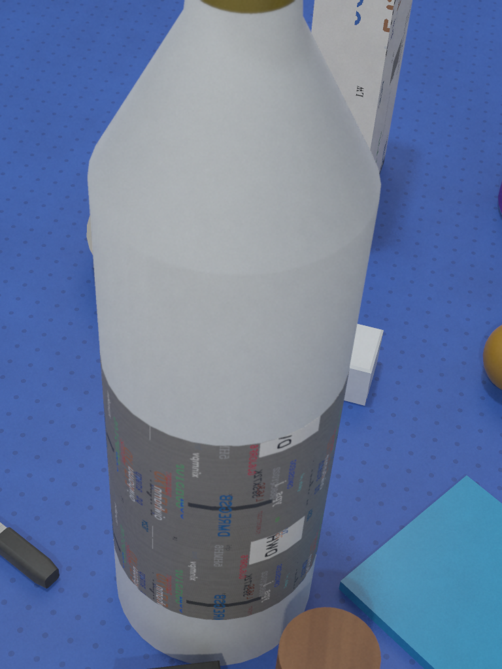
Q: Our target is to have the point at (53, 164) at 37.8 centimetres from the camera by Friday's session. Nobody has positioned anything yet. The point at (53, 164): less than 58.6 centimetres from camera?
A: no
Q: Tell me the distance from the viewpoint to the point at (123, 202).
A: 31 centimetres
